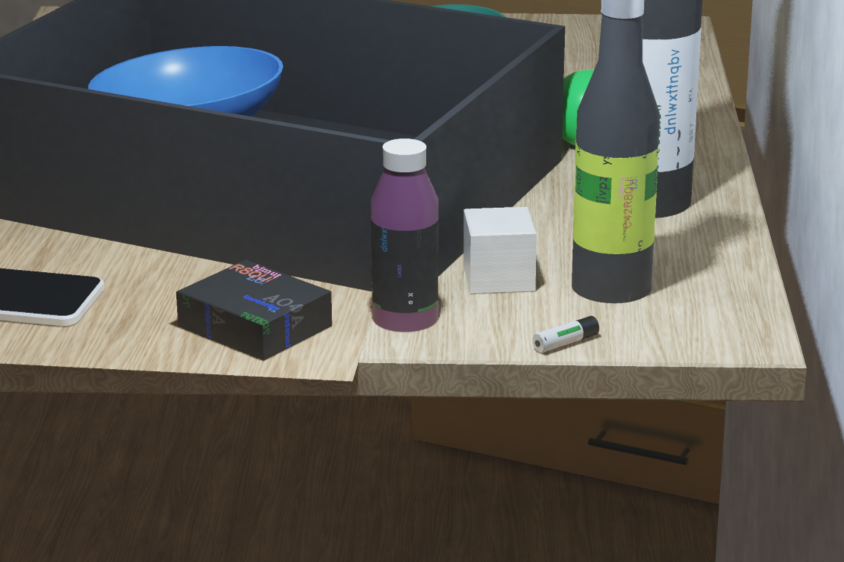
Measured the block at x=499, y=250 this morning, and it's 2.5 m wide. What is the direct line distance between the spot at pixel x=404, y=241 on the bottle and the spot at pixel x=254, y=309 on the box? approximately 0.11 m
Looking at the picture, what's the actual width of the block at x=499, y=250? I think there's been a mix-up: it looks like 0.05 m, not 2.5 m.
